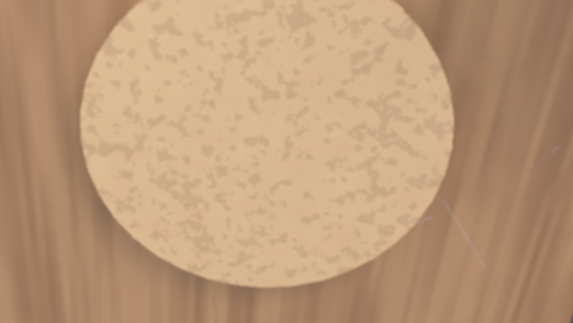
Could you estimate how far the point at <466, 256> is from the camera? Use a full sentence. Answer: Measured from the camera, the point at <466, 256> is 7.5 in away.
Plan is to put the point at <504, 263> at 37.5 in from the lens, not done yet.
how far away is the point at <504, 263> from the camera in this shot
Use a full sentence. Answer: Along the camera's viewing axis, the point at <504, 263> is 7.5 in out.
